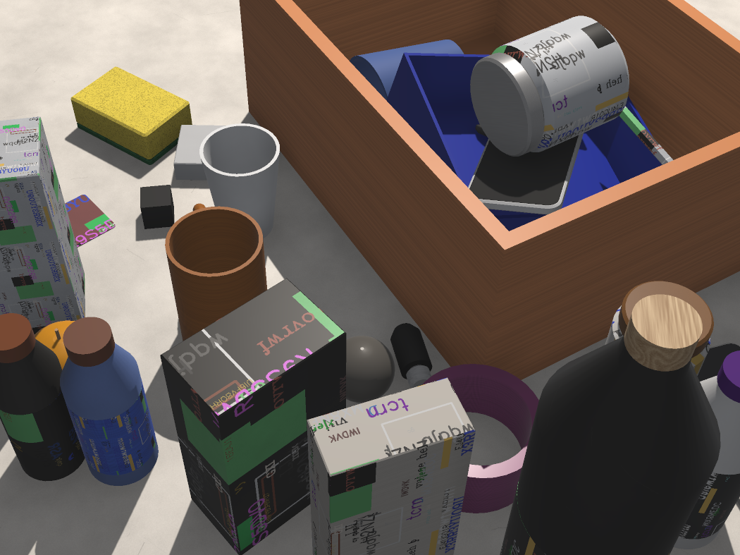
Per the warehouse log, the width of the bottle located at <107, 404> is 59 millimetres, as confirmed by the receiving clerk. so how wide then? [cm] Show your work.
True size ≈ 5.9 cm (given)
So the width is 5.9 cm.
